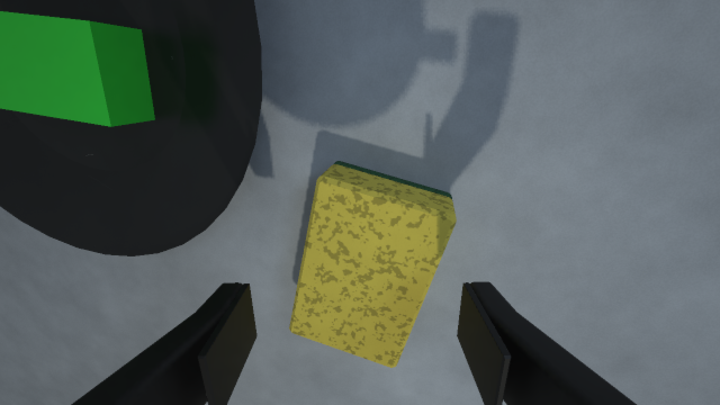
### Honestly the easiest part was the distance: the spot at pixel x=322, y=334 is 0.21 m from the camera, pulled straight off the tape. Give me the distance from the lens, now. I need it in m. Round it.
0.21 m

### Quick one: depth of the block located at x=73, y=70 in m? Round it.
0.17 m

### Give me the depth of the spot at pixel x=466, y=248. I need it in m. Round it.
0.21 m

